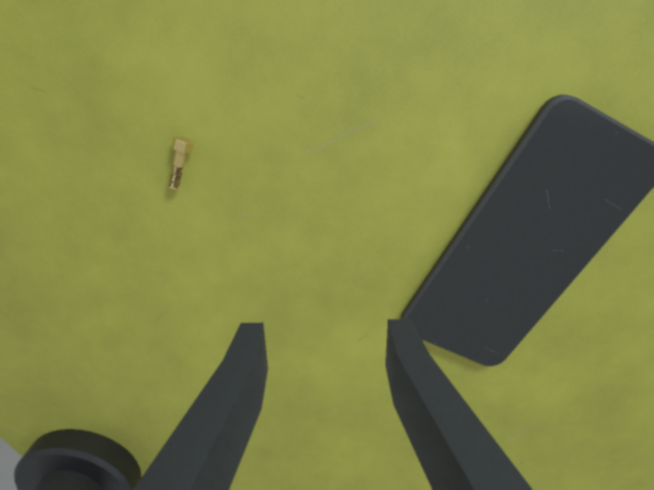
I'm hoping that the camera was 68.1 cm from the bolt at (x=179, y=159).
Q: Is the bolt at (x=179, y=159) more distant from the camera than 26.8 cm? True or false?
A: false
